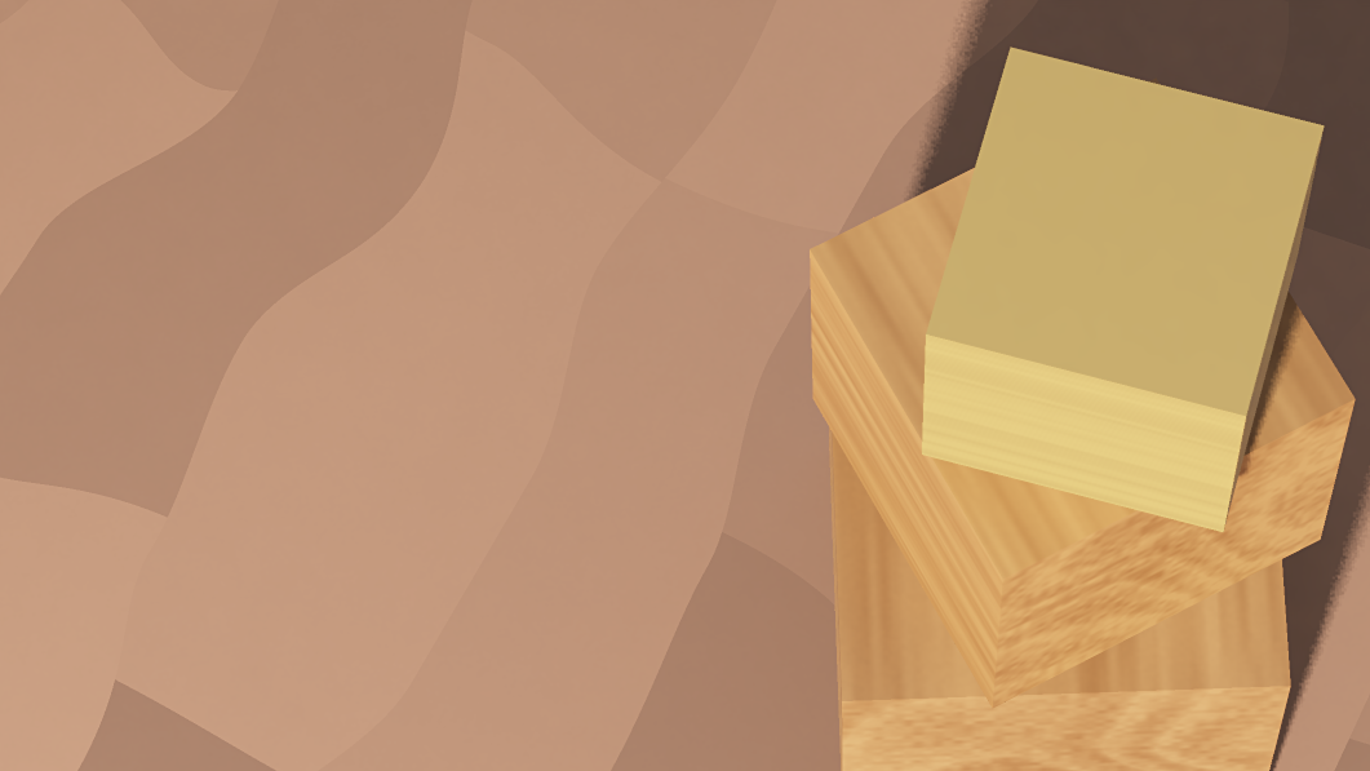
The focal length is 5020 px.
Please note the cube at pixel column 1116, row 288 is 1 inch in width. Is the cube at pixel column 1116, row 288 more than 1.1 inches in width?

nope

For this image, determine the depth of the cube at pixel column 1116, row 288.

14.9 inches.

